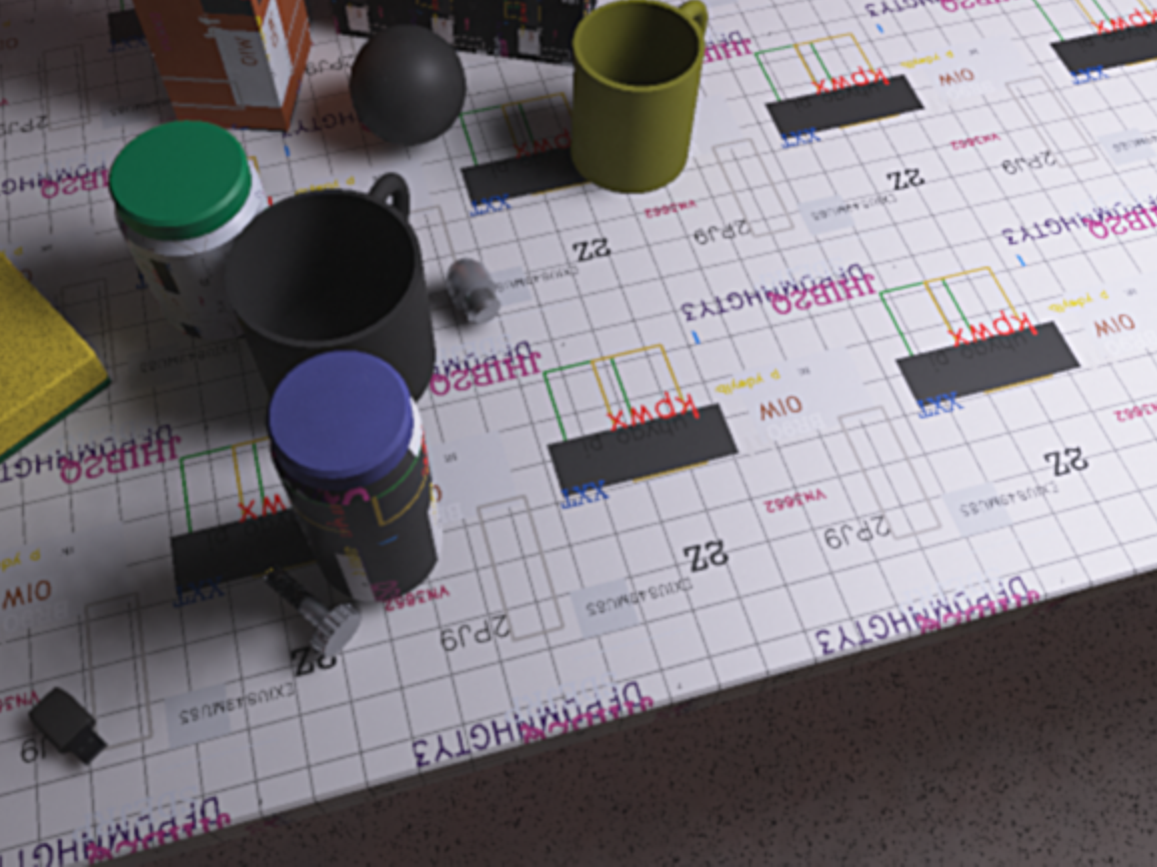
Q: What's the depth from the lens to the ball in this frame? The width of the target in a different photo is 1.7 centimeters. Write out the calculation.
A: Actual size ≈ 6.4 cm
Opposite edges: (349, 85), (465, 85)
Size in the image = 465 - 349 = 116 px
Focal length ≈ 1150 px
Distance from the camera = focal length * actual size / size in the image = 1150 * 6.4 / 116 = 63.4 cm
